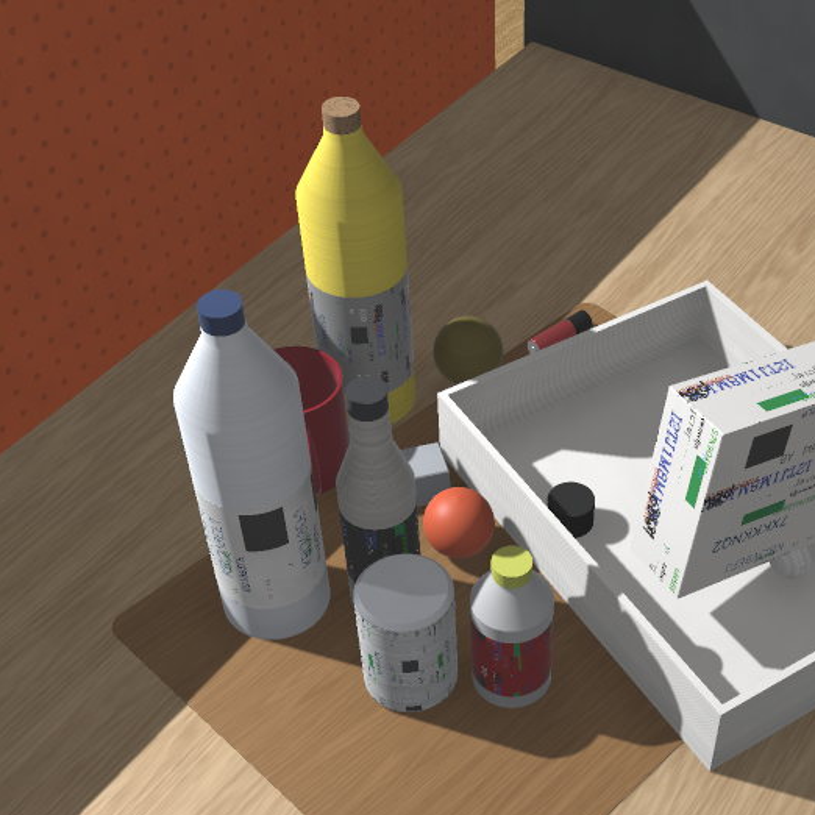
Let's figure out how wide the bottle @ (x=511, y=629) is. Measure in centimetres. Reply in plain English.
The bottle @ (x=511, y=629) has a width of 6 cm.
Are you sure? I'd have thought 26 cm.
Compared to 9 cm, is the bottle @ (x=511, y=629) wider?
No
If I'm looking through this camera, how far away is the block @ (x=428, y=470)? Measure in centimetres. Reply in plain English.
The block @ (x=428, y=470) has a depth from the camera of 119.8 cm.
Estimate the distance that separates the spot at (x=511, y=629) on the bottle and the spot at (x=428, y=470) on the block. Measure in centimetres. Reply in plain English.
Straight-line distance, the spot at (x=511, y=629) on the bottle to the spot at (x=428, y=470) on the block: 23.9 cm.
